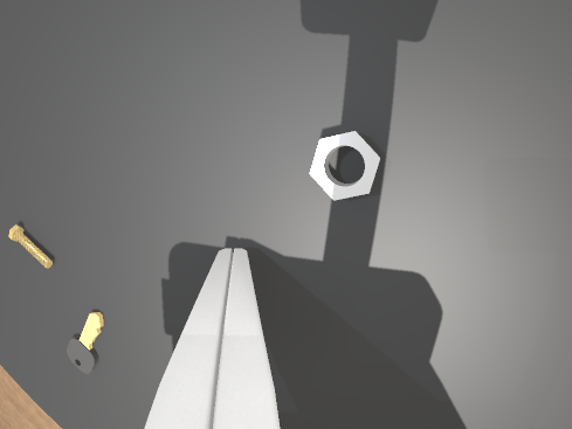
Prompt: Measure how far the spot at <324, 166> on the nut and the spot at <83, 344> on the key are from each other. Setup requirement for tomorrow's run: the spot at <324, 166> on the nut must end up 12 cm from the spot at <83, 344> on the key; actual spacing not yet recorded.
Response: It's about 14.6 cm.

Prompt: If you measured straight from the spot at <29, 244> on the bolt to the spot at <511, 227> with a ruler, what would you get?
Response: 21 cm

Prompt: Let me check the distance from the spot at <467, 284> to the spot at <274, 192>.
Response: Somewhere around 7.4 cm.

